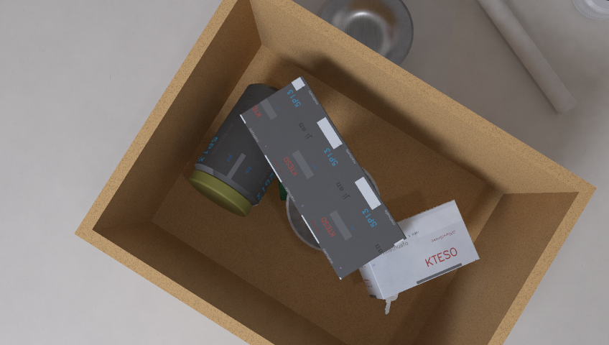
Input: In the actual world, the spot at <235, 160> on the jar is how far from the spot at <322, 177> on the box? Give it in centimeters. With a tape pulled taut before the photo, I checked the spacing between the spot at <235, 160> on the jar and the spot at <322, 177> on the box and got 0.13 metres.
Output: 13 cm
